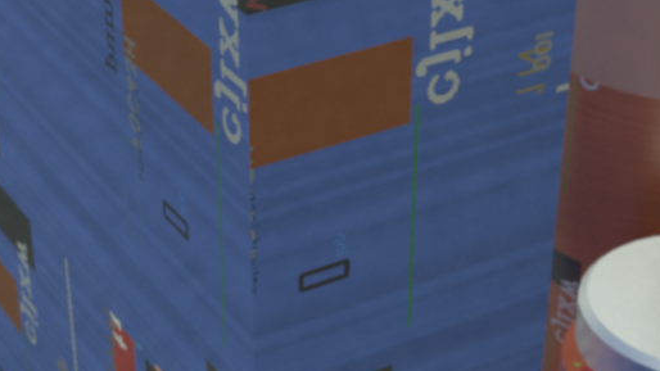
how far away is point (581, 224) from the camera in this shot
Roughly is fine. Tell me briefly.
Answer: Maybe 49 centimeters.
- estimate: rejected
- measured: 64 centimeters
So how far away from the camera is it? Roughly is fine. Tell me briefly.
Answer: 64 centimeters.
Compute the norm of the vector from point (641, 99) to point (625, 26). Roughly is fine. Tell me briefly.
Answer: It comes to 3 centimeters.
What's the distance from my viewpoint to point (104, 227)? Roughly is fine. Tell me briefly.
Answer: Depth: 40 centimeters.
